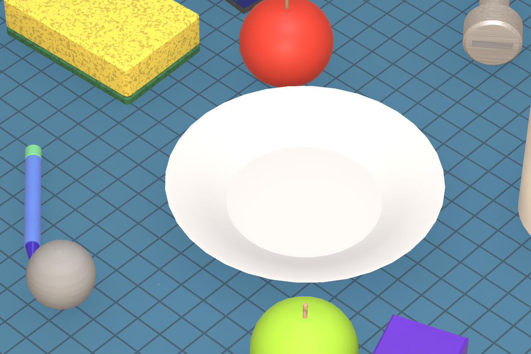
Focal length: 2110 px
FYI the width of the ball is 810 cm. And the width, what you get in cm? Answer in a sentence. It looks closer to 3.9 cm, so I'd double-check that 810 cm.
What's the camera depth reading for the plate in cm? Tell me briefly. Depth: 127.4 cm.
